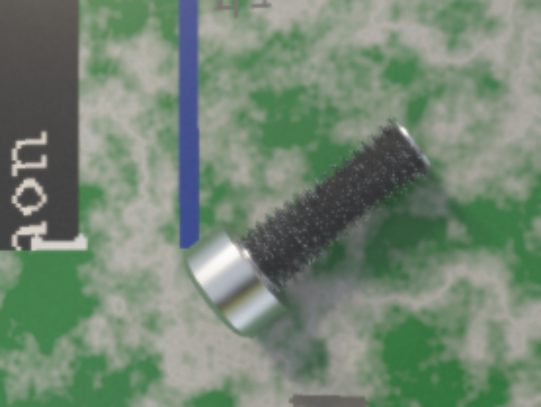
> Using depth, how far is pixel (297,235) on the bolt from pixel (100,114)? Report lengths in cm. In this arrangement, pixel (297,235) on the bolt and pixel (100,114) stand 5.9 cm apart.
5.9 cm
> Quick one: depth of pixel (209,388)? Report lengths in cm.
20 cm
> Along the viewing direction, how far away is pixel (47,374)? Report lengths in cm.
20.5 cm
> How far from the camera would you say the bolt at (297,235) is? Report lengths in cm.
18 cm
